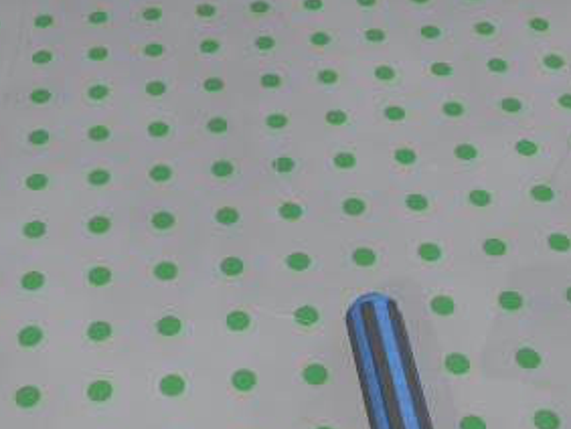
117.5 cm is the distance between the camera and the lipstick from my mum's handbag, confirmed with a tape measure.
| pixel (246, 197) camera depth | 33.5 cm. |
